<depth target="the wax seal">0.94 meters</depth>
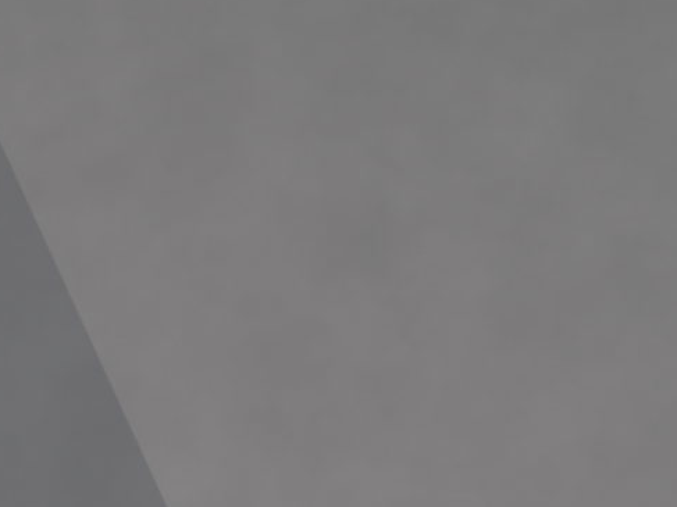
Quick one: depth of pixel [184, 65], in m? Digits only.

1.73

